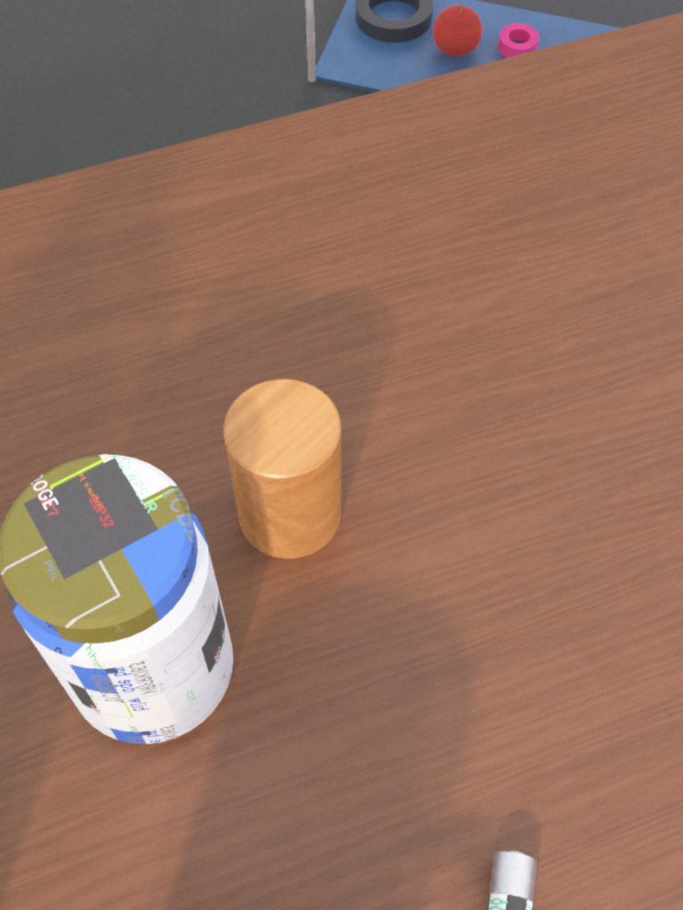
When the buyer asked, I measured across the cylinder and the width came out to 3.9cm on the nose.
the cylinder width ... 3.9cm
